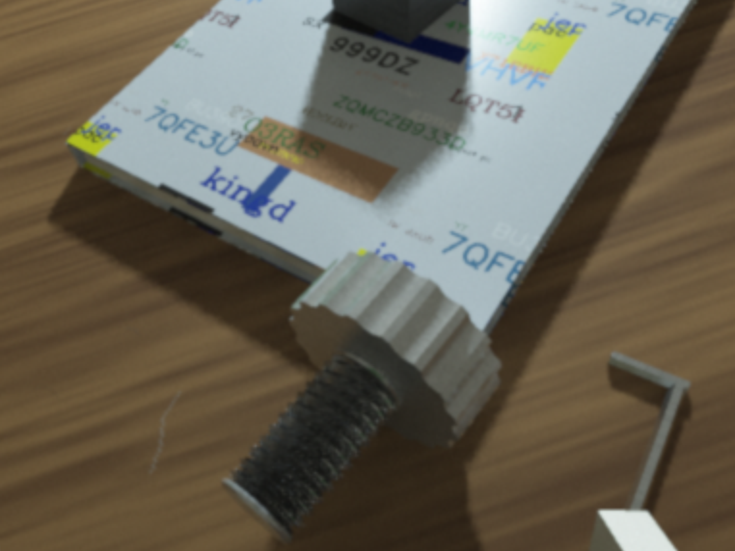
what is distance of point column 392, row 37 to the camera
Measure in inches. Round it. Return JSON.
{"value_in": 8}
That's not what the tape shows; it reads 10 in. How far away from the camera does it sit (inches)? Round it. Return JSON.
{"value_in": 10}
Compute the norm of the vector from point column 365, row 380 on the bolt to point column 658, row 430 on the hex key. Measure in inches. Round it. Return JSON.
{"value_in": 3}
